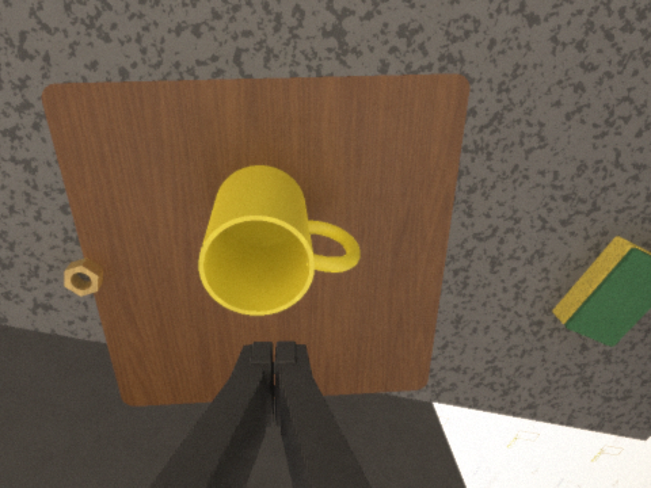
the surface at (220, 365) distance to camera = 0.437 m
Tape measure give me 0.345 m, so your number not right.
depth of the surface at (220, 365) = 0.345 m
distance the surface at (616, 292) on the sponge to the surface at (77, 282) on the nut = 0.356 m
